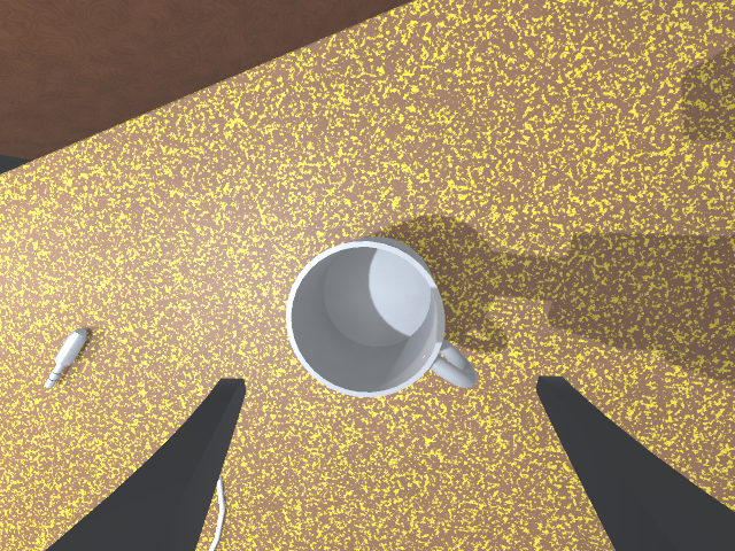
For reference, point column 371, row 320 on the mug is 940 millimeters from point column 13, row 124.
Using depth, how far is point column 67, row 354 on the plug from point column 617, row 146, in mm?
about 403 millimetres
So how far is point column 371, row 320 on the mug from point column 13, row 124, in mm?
940 millimetres
